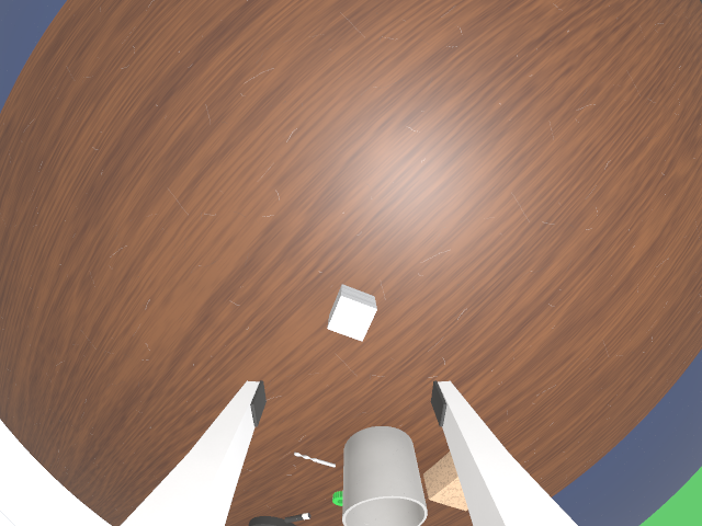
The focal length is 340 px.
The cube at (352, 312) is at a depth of 297 mm.
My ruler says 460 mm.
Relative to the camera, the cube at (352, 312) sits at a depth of 460 mm.
